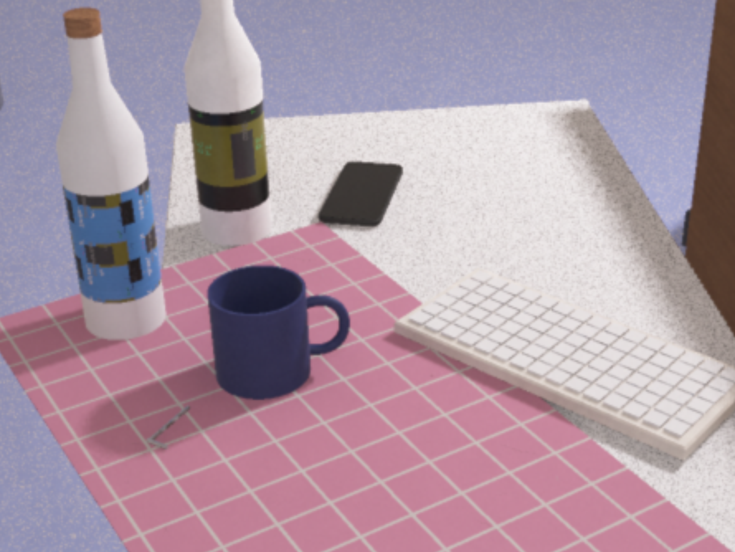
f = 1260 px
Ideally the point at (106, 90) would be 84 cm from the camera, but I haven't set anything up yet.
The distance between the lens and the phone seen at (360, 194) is 141 cm.
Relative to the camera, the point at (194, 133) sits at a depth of 128 cm.
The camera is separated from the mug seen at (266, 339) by 106 cm.
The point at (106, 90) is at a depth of 108 cm.
